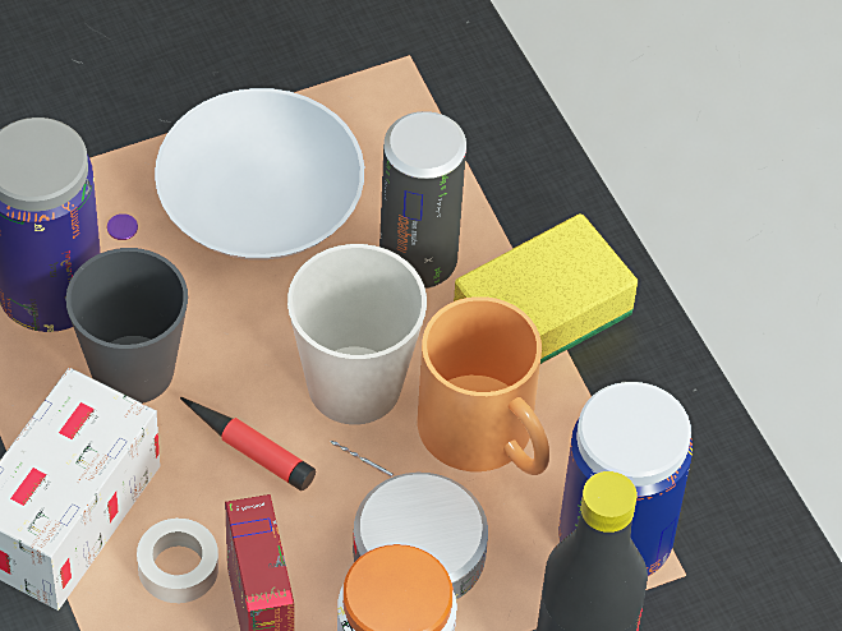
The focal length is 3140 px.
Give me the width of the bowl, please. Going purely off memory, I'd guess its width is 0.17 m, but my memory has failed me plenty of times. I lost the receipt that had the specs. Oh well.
Approx. 0.14 m.

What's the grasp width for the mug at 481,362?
Approx. 0.07 m.

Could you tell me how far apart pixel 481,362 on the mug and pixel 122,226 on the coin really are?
Approx. 0.27 m.

